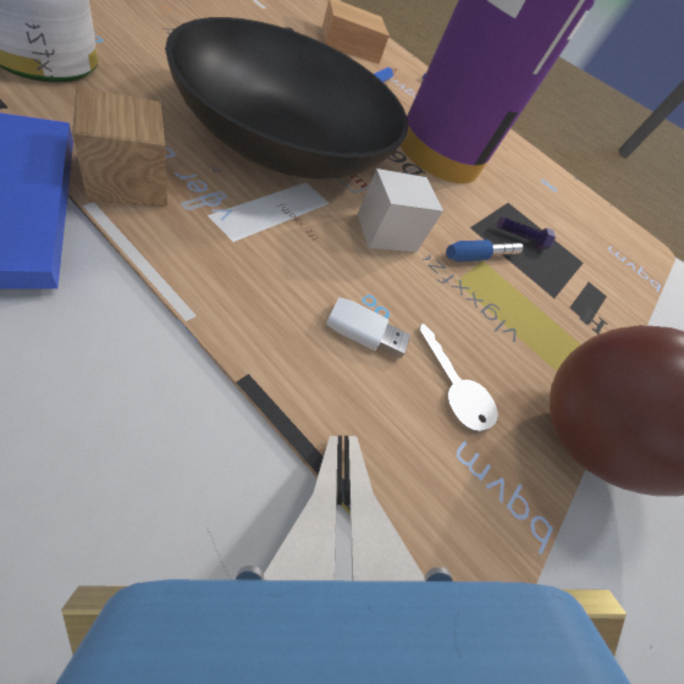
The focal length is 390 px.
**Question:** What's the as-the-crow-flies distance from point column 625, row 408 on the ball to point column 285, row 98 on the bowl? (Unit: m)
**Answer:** 0.26

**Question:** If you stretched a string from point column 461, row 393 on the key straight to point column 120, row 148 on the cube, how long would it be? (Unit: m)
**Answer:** 0.171

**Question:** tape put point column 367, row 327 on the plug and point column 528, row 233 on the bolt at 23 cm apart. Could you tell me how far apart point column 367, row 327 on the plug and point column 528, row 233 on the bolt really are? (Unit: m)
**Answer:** 0.23

